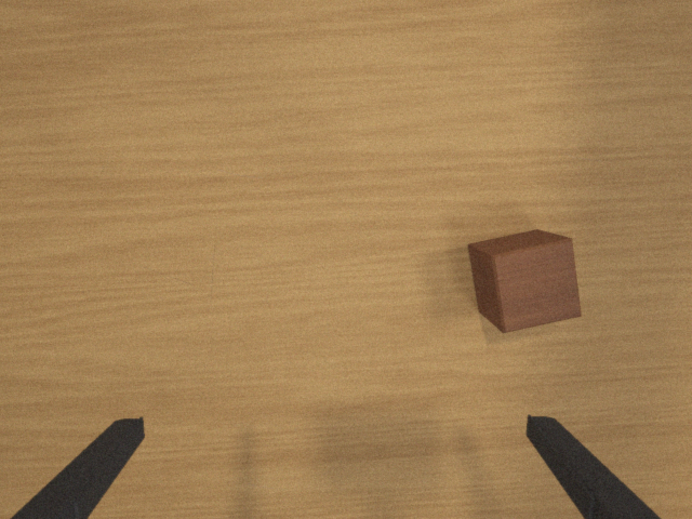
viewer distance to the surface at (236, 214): 22.2 centimeters.
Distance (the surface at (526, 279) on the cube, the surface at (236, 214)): 13.2 centimeters.
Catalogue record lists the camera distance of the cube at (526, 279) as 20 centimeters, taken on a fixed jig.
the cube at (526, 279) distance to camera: 20 centimeters.
